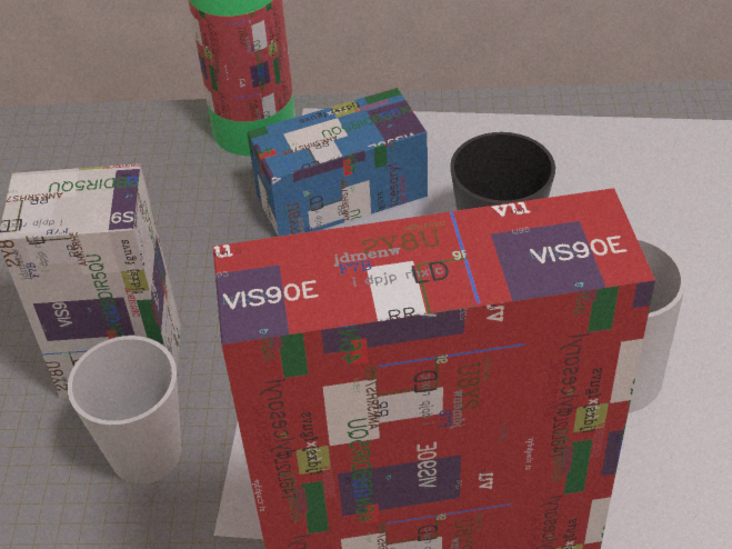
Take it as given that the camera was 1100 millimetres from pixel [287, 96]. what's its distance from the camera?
1100 millimetres.
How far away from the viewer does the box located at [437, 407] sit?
591 millimetres.
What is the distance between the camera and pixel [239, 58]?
1035 millimetres.
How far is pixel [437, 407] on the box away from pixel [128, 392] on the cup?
371 millimetres.
